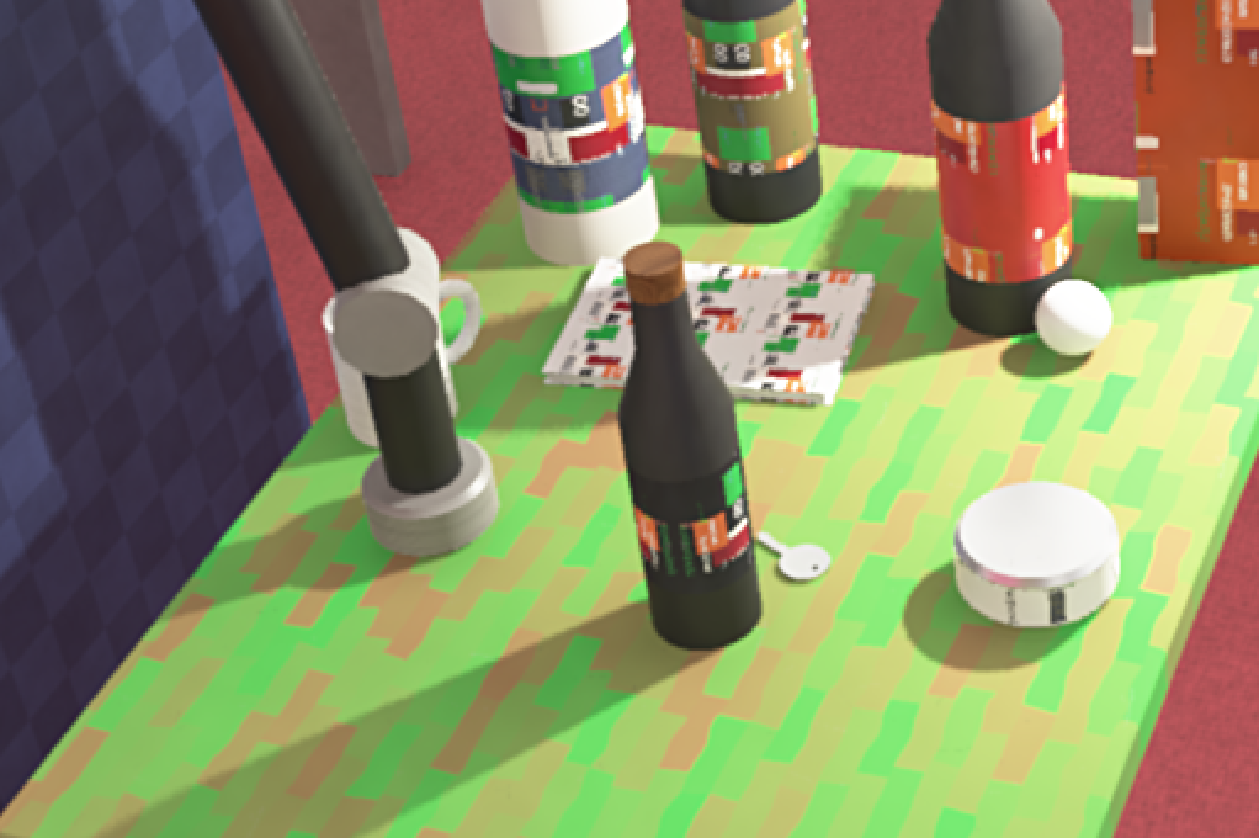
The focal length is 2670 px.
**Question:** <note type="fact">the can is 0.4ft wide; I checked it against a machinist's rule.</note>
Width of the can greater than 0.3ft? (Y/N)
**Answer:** Y

